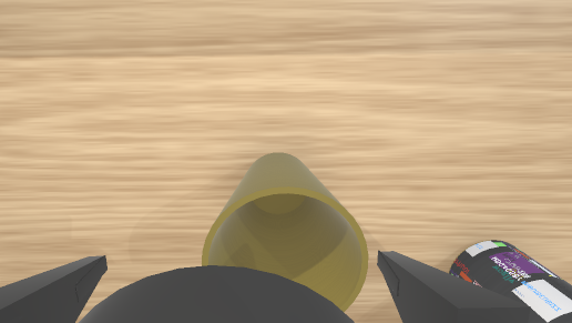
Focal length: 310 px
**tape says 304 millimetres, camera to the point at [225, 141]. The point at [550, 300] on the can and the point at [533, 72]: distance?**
about 200 millimetres

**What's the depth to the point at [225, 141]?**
304 millimetres

